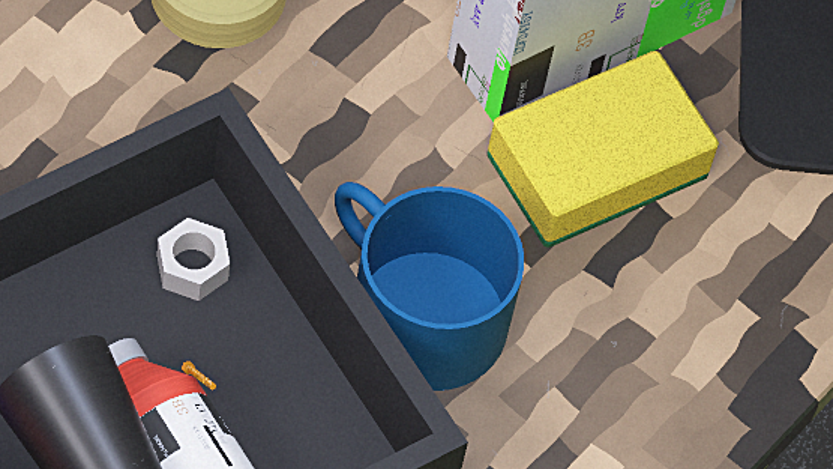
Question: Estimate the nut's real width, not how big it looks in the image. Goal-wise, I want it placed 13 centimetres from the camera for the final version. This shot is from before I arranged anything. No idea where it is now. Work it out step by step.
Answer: Distance from the camera ≈ 216.9 cm
Endpoints: (158, 259), (228, 259)
Apparent size = 228 - 158 = 70 px
Focal length ≈ 3750 px
Physical size = distance from the camera × apparent size / focal length = 216.9 × 70 / 3750 = 4.0 cm
